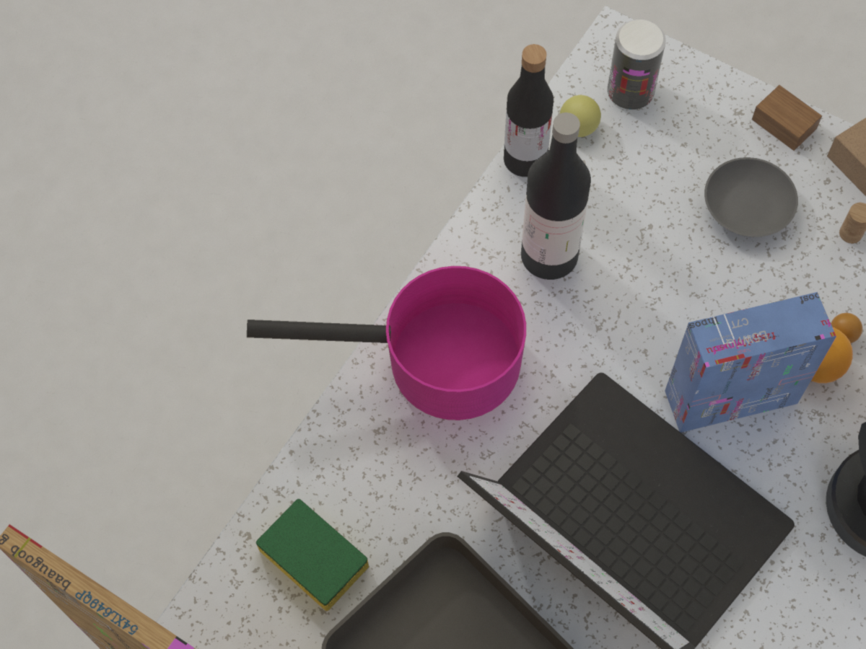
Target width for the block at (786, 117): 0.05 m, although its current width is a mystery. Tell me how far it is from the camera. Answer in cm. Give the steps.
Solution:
Actual size: about 8.0 cm
Endpoints: (763, 100), (810, 134)
Size in the image = sqrt((810 - 763)^2 + (134 - 100)^2) = 58 px
Focal length: about 1370 px
Depth = focal length * actual size / size in the image = 1370 * 8.0 / 58 = 189.0 cm
